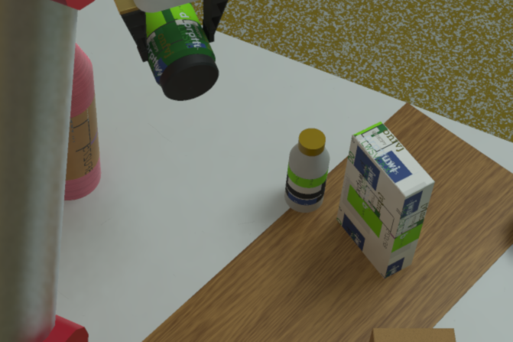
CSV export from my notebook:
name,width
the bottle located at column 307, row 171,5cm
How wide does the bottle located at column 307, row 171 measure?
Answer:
5cm
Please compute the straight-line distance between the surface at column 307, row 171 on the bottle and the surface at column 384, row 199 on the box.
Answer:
12cm
